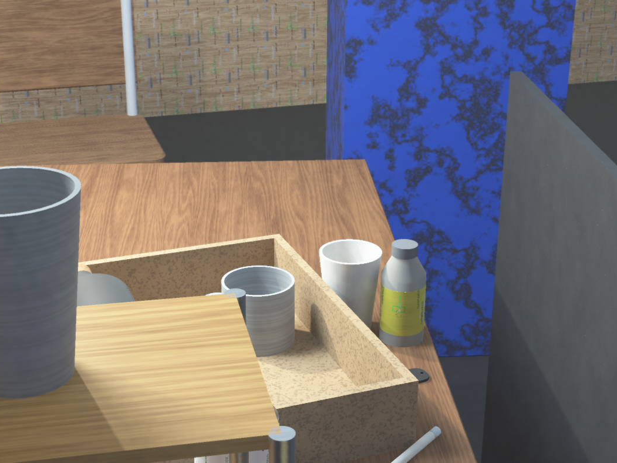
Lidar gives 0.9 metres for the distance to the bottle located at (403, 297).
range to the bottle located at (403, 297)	0.9 metres
